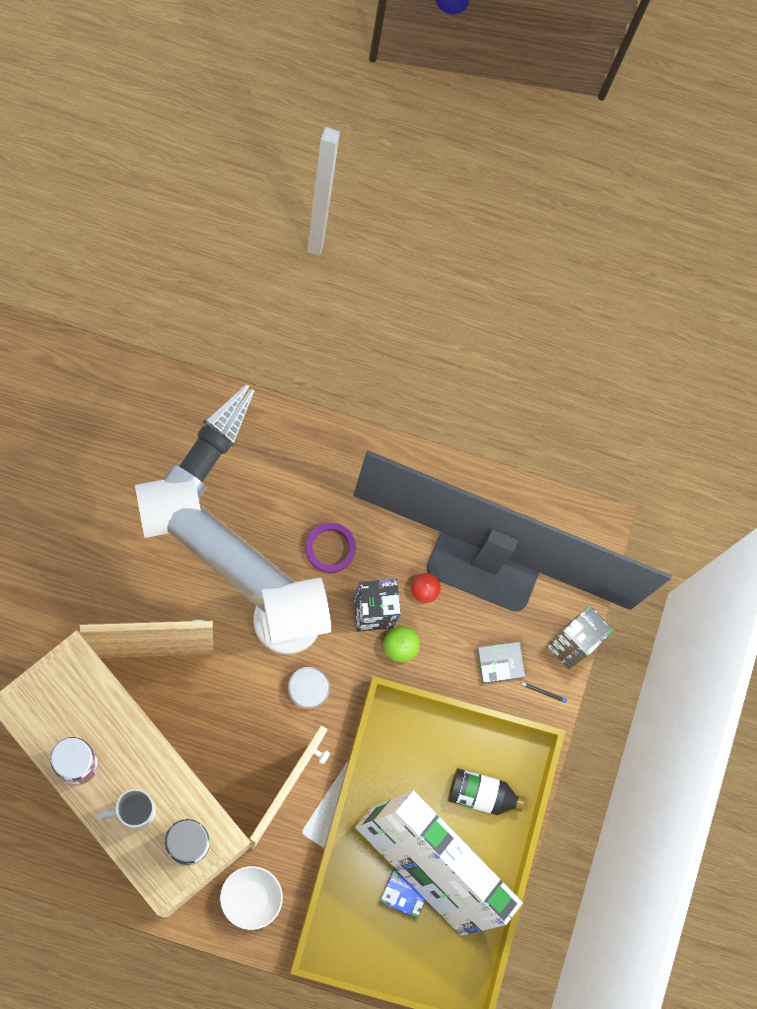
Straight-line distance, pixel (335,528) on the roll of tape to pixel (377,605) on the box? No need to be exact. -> Estimated: 0.3 m.
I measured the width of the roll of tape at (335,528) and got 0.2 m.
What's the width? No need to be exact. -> 0.2 m
